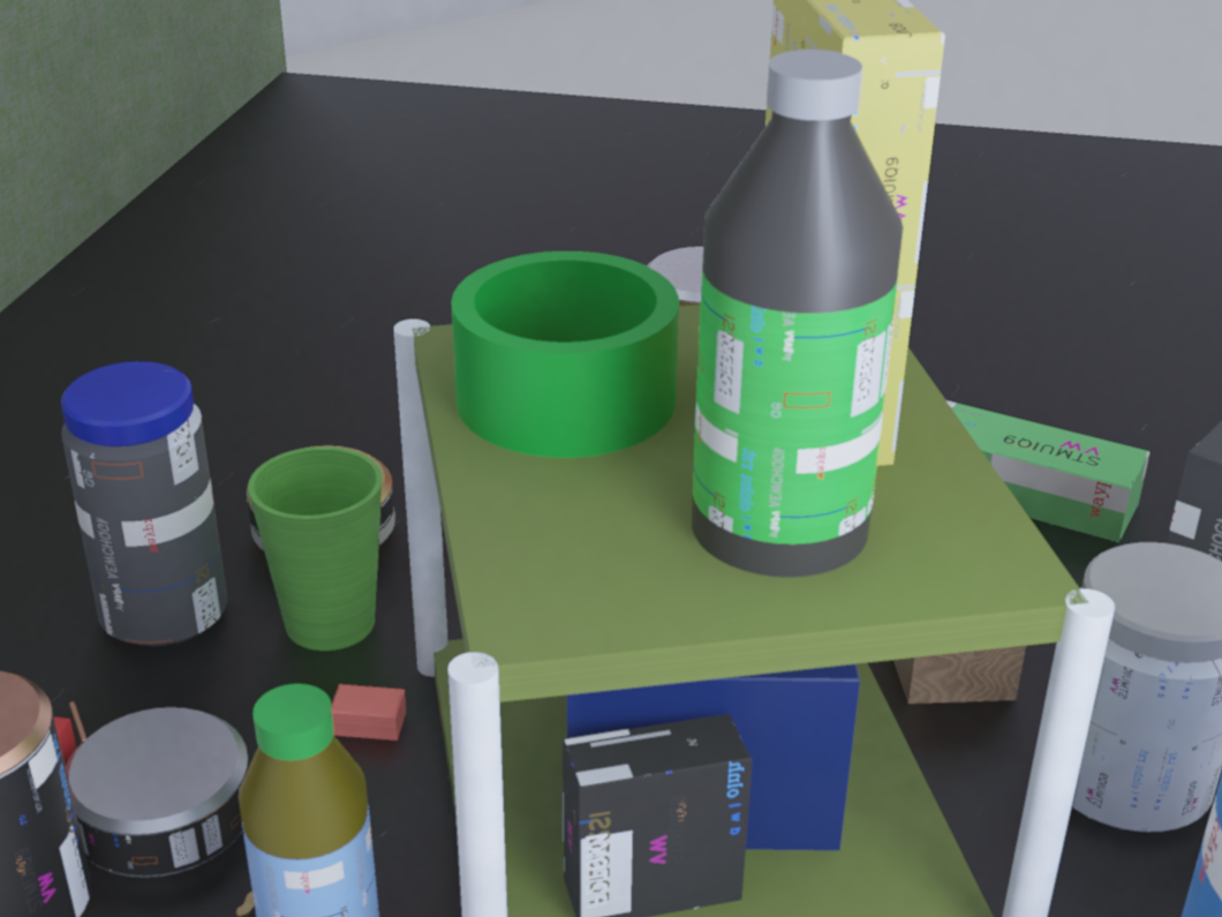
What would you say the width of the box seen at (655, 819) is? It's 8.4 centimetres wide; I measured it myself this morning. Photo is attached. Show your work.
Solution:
Actual size ≈ 8.4 cm, as given
Answer: 8.4 cm
